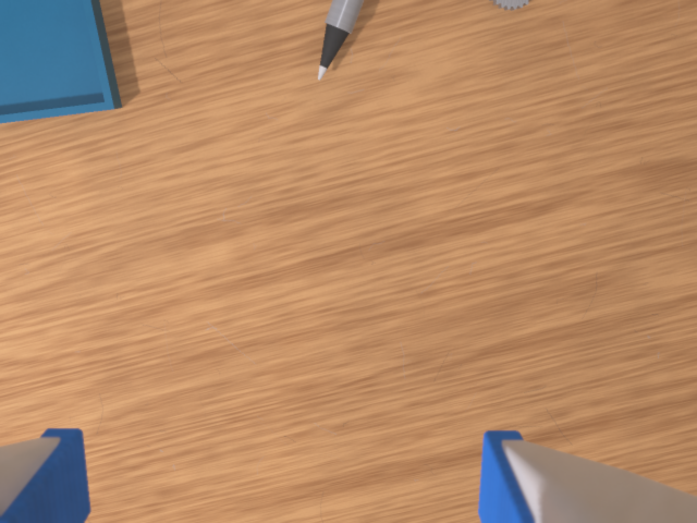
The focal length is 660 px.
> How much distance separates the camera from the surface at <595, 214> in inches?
Roughly 13.7 in from the viewpoint.
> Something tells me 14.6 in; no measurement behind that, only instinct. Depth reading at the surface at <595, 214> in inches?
Roughly 13.7 in from the viewpoint.
